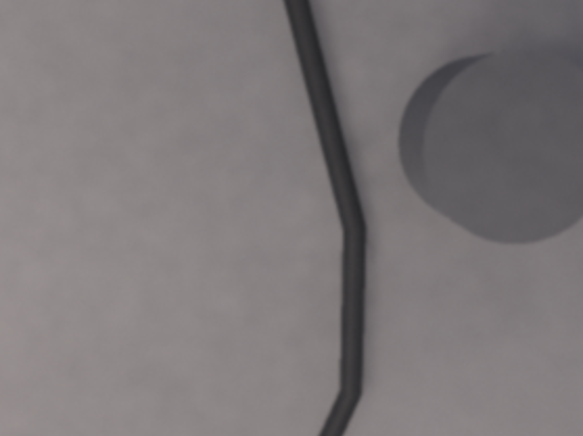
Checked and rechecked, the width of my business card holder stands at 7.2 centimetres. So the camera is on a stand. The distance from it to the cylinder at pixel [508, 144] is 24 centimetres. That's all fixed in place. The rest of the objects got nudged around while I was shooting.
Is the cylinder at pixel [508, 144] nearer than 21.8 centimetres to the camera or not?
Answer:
nope
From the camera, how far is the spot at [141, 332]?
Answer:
28.3 centimetres
